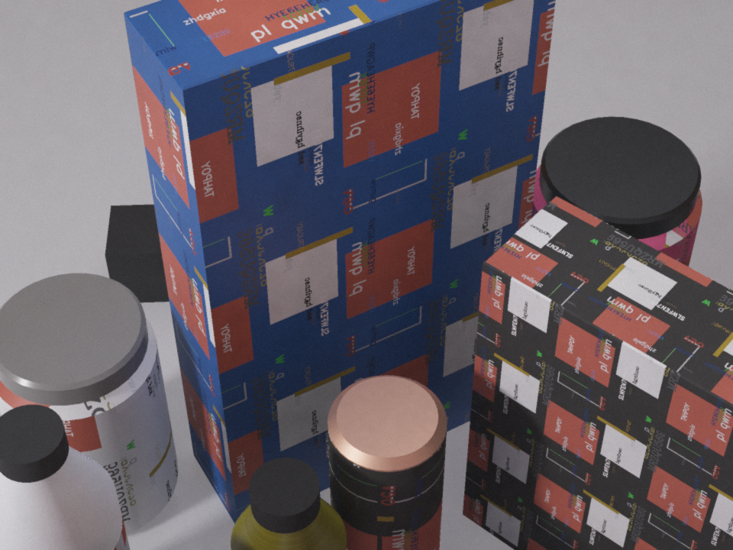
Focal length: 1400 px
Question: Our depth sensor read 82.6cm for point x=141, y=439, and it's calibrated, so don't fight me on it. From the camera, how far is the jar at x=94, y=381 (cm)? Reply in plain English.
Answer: The range from the camera to the jar at x=94, y=381 is 77.3cm.

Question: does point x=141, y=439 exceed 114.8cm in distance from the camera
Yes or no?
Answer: No

